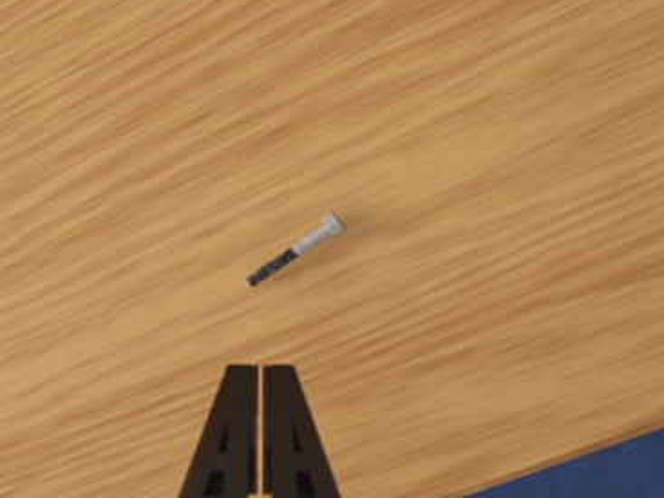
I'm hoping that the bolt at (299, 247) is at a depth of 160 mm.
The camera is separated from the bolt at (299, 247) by 143 mm.
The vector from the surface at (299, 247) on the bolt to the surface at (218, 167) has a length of 27 mm.
